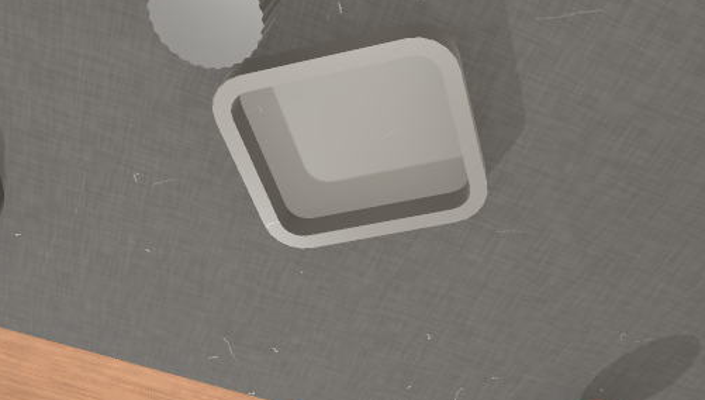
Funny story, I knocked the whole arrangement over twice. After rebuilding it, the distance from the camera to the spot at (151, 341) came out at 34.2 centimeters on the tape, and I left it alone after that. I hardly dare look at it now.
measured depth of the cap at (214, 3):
20.5 centimeters
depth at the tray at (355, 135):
25.4 centimeters
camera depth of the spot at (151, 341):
34.2 centimeters
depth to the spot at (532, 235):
27.6 centimeters
